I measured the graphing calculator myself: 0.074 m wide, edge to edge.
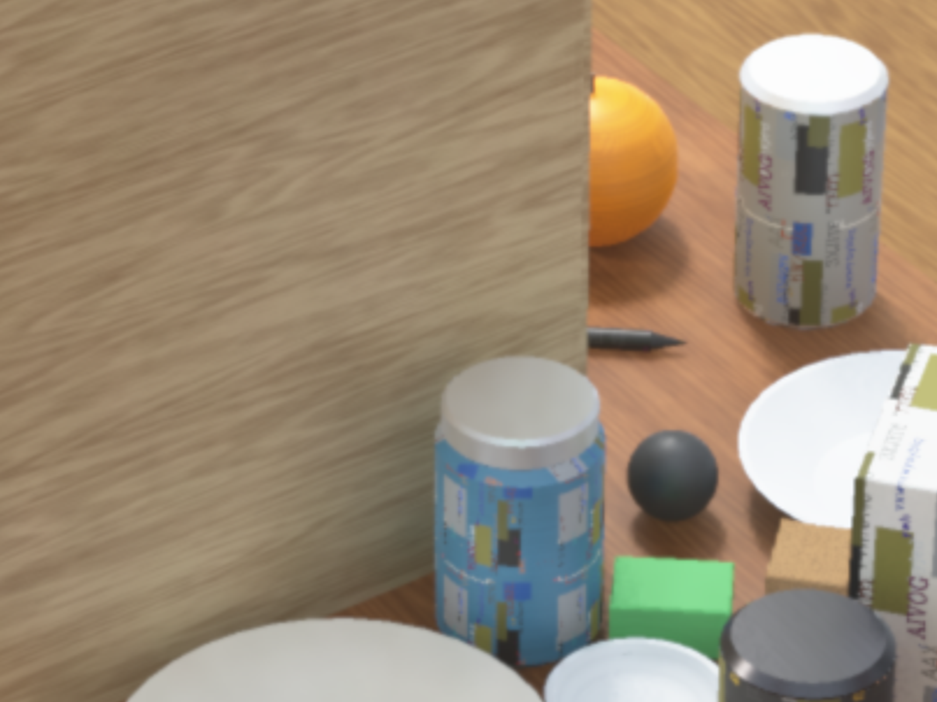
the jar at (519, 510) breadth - 0.07 m
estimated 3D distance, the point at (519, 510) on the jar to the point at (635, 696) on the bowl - 0.1 m
